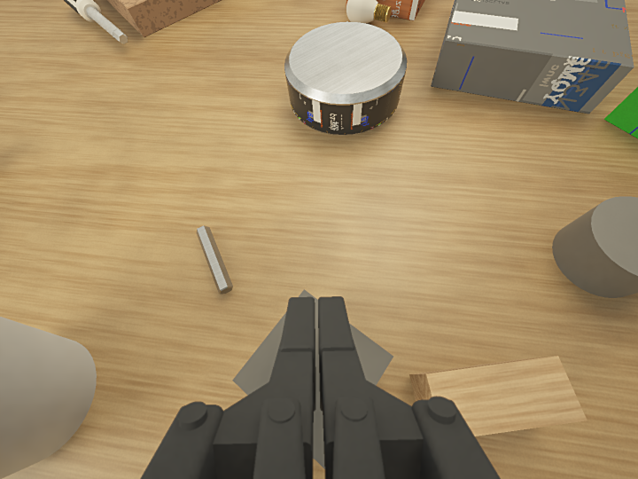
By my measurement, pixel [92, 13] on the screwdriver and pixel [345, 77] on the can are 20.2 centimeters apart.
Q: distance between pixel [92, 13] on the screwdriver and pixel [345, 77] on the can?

20.2 centimeters

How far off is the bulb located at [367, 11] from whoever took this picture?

18.4 centimeters

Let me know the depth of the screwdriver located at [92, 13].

20.4 centimeters

